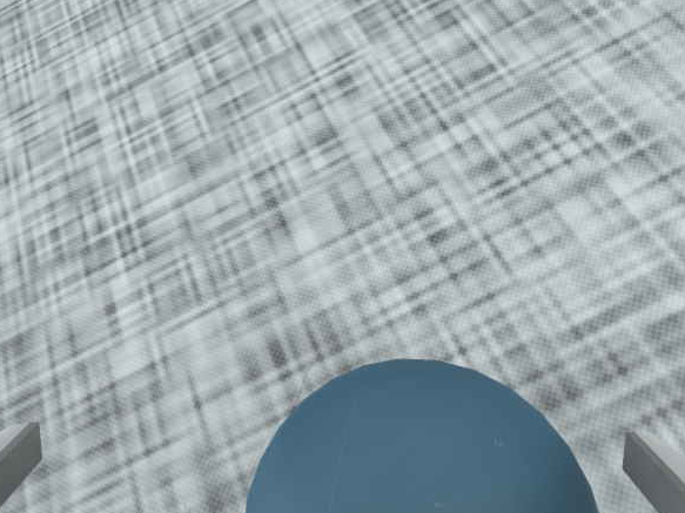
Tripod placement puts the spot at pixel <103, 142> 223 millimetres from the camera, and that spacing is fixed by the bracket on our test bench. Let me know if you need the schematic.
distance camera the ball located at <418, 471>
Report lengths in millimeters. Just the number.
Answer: 90
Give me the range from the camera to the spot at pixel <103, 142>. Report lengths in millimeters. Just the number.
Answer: 223
